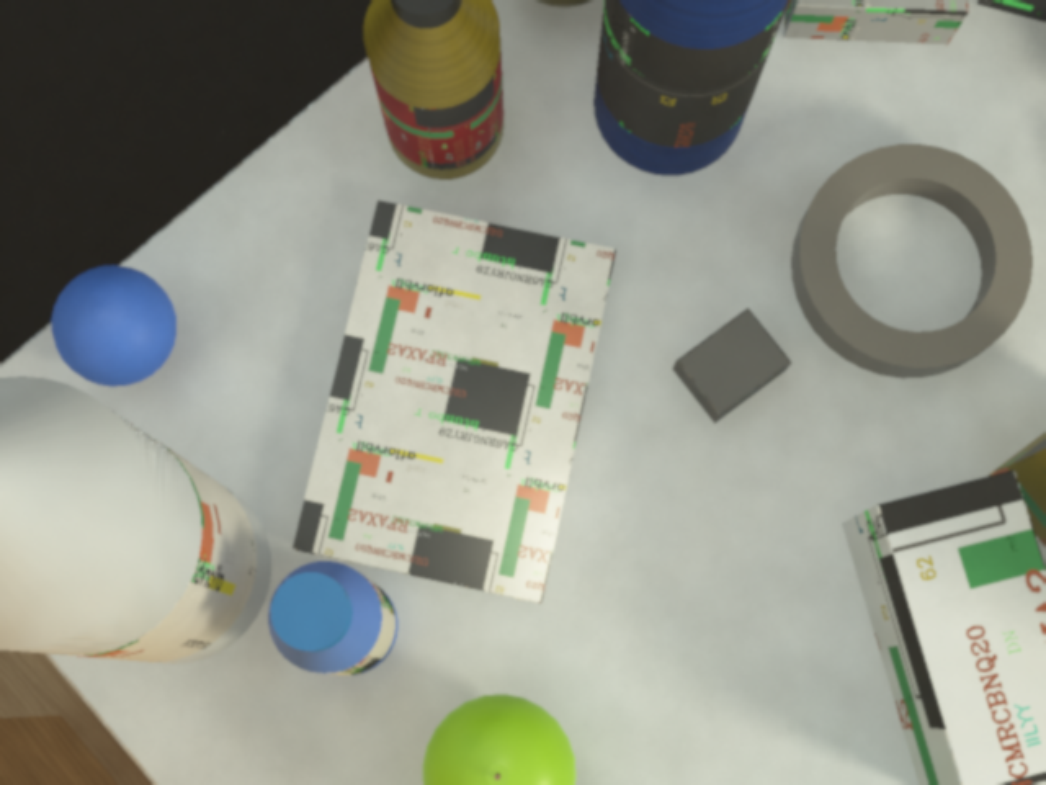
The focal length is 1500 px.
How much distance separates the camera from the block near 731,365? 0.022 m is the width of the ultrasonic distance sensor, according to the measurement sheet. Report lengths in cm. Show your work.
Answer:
Actual span ~ 4.6 cm
Edge pixels: (693, 394), (770, 336)
Span in the image = sqrt((770 - 693)**2 + (394 - 336)**2) = 96 px
Depth = focal length * actual span / span in the image = 1500 * 4.6 / 96 = 71.9 cm
